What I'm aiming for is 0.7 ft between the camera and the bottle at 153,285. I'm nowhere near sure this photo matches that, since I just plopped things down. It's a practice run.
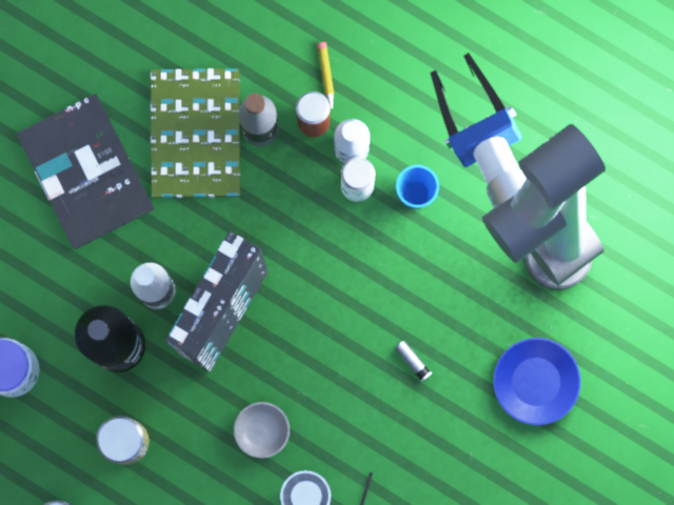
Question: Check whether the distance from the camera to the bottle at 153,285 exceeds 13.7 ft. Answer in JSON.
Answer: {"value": false}

